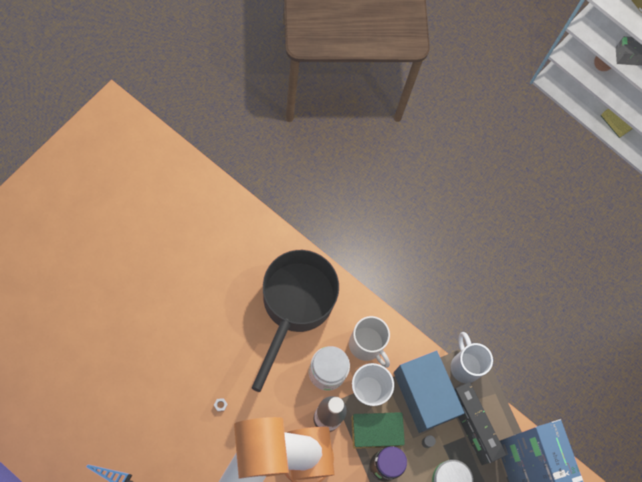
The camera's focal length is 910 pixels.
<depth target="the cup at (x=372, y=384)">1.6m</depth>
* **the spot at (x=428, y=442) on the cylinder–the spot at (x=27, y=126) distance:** 1.4m
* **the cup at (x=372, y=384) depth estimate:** 1.6m
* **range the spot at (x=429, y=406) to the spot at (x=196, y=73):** 1.3m
